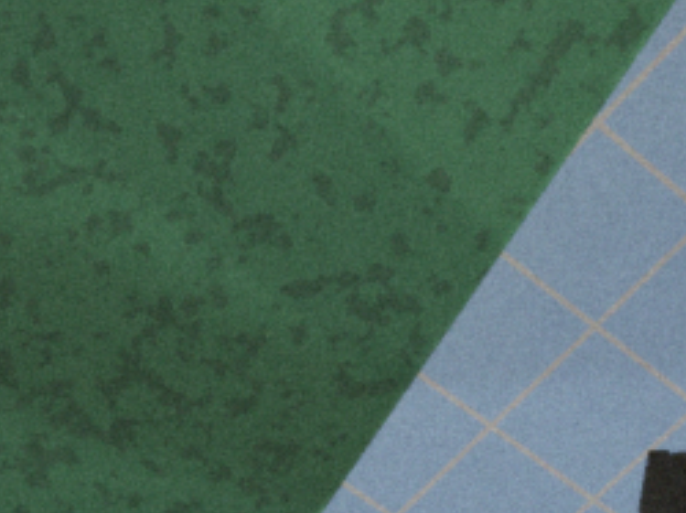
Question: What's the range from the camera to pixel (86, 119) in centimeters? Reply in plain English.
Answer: The camera depth at pixel (86, 119) is 6.4 cm.

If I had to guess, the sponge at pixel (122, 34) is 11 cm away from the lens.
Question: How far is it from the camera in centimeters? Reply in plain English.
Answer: The sponge at pixel (122, 34) has a depth from the camera of 6.2 cm.

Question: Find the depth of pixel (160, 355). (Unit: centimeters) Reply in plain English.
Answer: Measured from the camera, pixel (160, 355) is 7.3 cm away.

